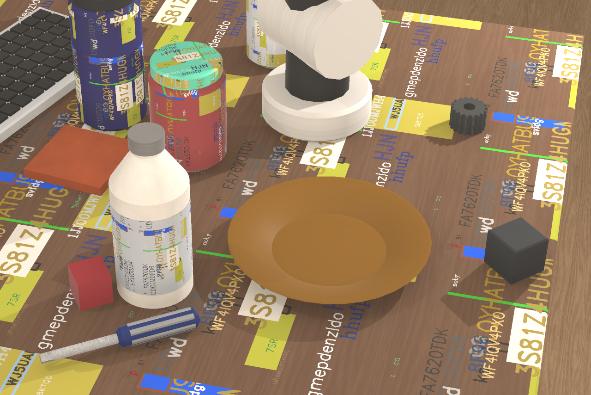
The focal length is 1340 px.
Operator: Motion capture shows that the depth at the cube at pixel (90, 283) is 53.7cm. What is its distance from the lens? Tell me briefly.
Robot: According to the information above, 53.7cm.
